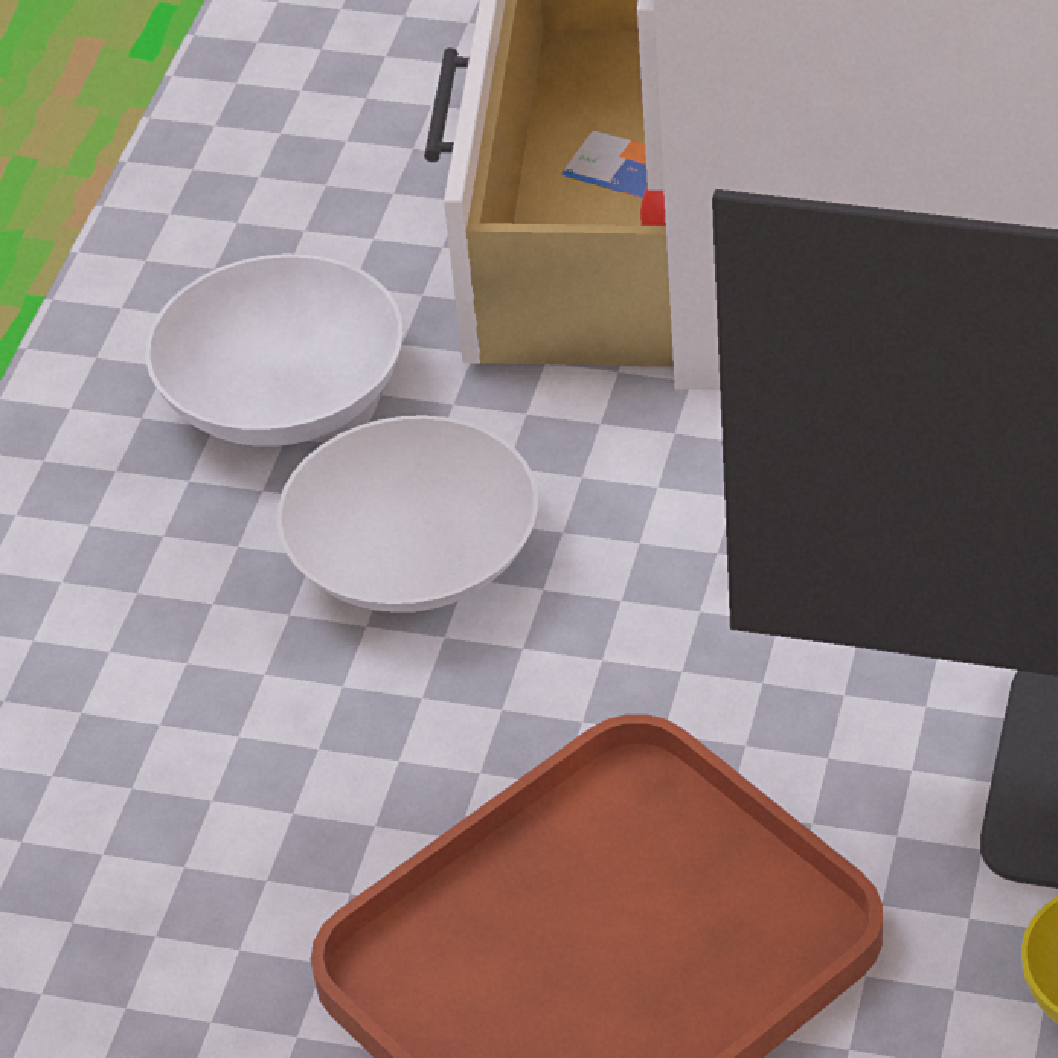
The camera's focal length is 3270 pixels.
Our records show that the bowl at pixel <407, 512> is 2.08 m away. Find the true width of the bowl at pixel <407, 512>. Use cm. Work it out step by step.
Distance from the camera = 208.0 cm, as given
Opposite edges: (278, 514), (535, 514)
Apparent size = 535 - 278 = 257 px
Physical size = distance from the camera · apparent size / focal length = 208.0 · 257 / 3270 = 16.3 cm
